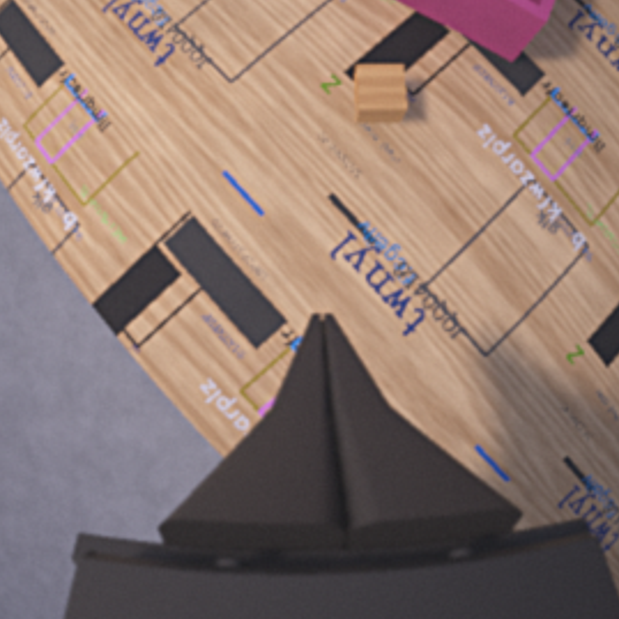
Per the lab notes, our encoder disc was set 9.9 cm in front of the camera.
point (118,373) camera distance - 112.7 cm.
